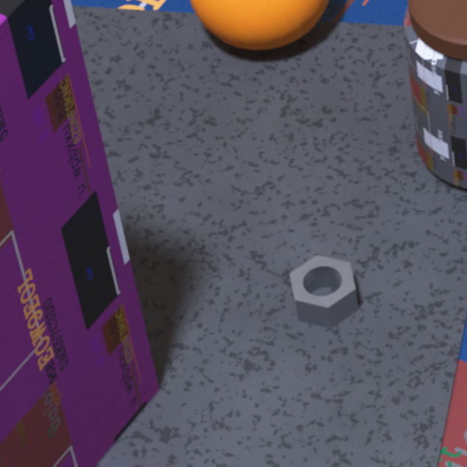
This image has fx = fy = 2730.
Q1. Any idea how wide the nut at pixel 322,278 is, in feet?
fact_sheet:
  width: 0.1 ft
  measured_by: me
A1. 0.1 ft

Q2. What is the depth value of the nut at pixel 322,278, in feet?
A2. about 4.5 ft

